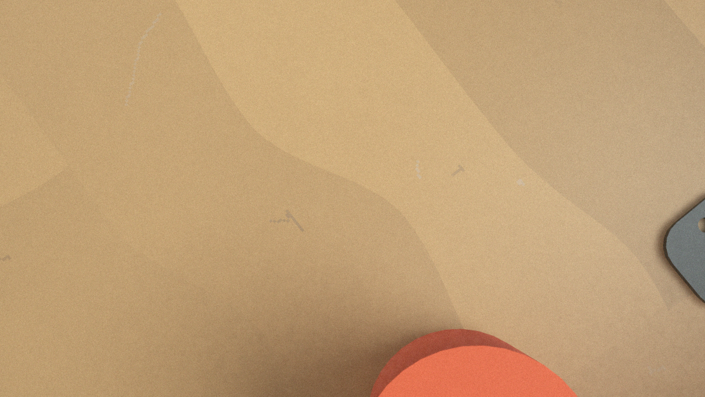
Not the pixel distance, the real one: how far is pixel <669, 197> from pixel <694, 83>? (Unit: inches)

1.2 inches

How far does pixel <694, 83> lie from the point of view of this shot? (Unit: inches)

11.8 inches

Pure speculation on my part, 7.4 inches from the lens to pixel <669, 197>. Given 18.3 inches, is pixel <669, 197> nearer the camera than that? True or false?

true

